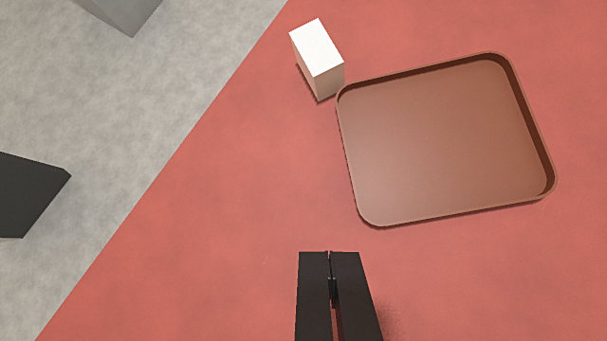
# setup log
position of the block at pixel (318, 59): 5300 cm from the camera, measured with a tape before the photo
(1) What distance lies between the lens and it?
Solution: About 24.6 cm, going by the photo. Is 5300 cm a typo?
